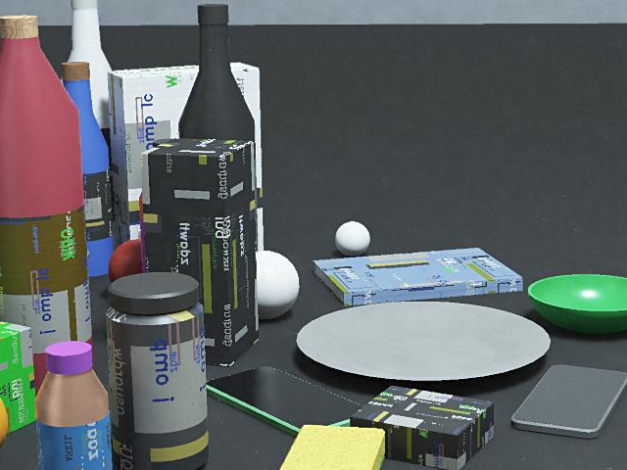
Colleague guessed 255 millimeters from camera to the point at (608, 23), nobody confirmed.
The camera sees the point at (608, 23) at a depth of 4364 millimeters.
